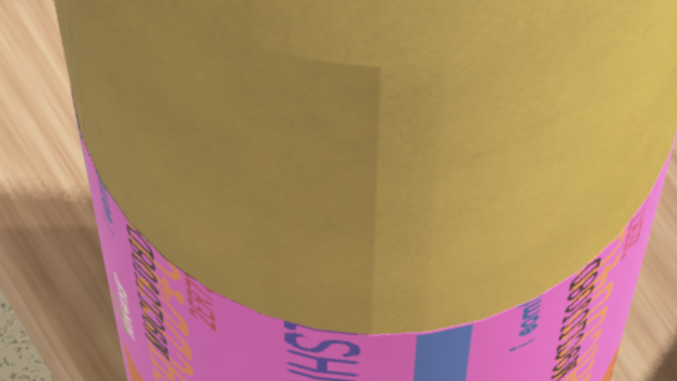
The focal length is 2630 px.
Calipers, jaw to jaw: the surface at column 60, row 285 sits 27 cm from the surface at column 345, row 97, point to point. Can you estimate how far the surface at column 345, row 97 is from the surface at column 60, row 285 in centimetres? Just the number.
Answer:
27
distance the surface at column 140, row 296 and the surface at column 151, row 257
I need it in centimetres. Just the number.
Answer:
2.6
